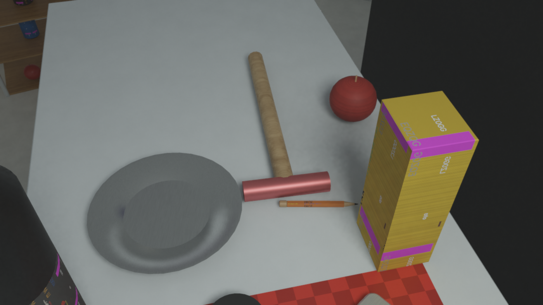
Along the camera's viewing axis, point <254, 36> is 91 cm out.
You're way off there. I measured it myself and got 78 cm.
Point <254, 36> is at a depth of 78 cm.
